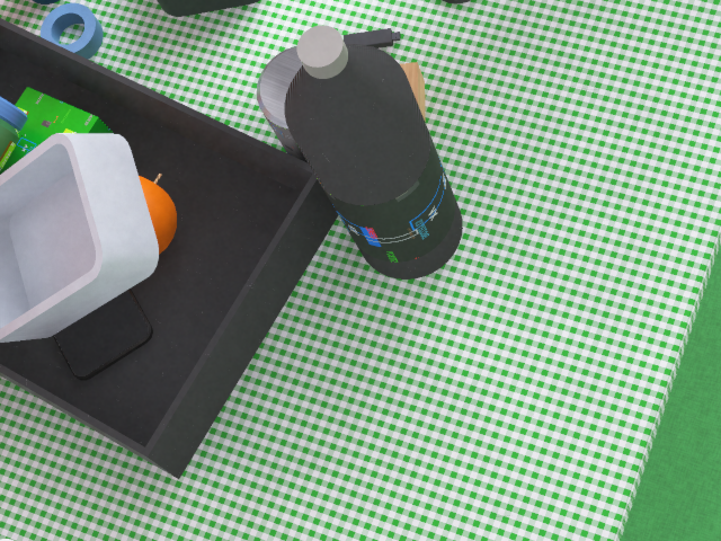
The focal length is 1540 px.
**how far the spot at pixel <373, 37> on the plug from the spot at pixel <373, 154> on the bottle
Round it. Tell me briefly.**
Roughly 31 centimetres in a straight line.

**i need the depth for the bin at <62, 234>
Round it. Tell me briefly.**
I'd estimate 122 centimetres.

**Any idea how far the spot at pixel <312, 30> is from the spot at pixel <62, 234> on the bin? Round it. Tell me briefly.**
I get 34 centimetres.

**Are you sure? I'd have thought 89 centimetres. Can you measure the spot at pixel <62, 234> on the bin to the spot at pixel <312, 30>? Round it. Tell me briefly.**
Estimated: 34 centimetres.

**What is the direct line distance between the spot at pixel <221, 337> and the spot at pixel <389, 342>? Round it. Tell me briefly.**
About 14 centimetres apart.

